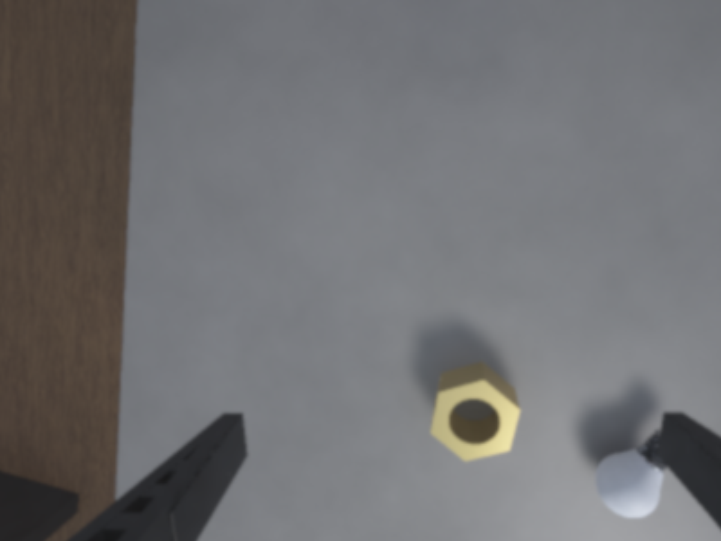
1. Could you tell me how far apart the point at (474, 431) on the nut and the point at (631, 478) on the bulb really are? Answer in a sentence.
The vector from the point at (474, 431) on the nut to the point at (631, 478) on the bulb has a length of 7.4 cm.
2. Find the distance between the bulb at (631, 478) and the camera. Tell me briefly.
The bulb at (631, 478) sits 17.5 cm from the camera.
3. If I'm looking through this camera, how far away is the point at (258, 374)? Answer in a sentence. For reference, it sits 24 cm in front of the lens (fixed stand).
The distance between the lens and the point at (258, 374) is 24 cm.
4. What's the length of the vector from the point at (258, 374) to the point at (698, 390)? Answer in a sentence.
Measured in 3D, the distance from the point at (258, 374) to the point at (698, 390) is 22.7 cm.
